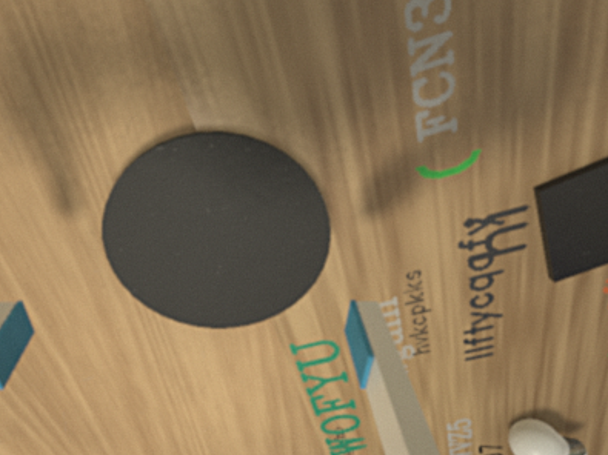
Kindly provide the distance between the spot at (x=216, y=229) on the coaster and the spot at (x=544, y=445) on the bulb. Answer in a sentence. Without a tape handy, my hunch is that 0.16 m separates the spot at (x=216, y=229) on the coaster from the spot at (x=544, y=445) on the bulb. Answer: I'd say 0.208 m.
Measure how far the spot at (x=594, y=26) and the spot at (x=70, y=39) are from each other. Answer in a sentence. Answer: It comes to 0.163 m.
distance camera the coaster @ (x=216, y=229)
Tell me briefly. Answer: Roughly 0.157 m from the viewpoint.
